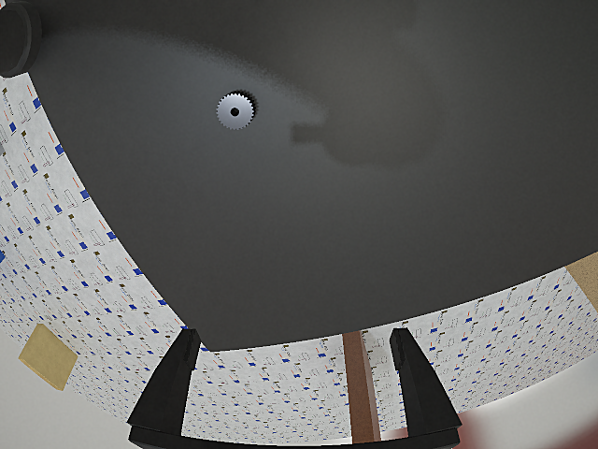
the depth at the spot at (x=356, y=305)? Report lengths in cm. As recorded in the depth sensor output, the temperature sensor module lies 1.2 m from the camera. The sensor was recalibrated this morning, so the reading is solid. 40.8
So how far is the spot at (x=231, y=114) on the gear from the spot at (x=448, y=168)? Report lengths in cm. 22.5
